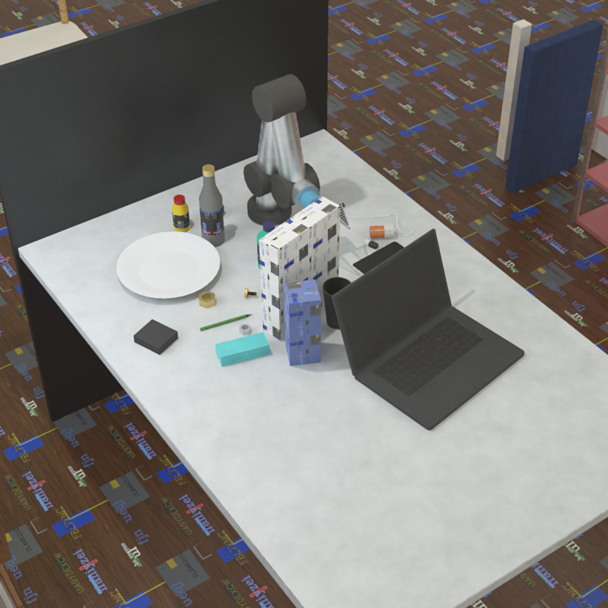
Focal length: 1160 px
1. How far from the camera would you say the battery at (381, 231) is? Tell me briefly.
Depth: 3.02 meters.
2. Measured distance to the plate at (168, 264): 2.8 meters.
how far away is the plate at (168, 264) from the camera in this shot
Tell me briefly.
2.8 meters.
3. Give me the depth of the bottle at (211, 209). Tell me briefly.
2.78 meters from the camera.
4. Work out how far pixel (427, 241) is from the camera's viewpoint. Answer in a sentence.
It's 2.58 meters away.
